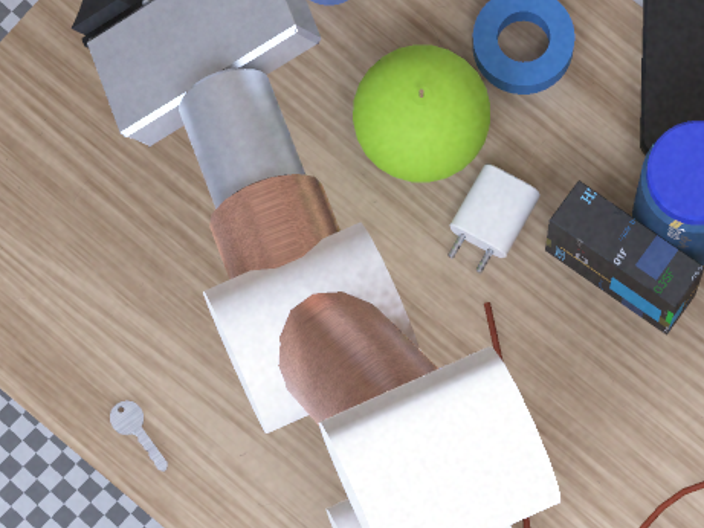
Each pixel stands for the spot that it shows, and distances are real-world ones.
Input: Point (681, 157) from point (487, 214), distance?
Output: Going straight from point (681, 157) to point (487, 214) covers 0.15 m.
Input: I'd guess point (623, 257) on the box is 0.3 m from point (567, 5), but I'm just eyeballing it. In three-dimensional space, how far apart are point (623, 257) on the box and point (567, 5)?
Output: From point (623, 257) on the box to point (567, 5) it is 0.19 m.
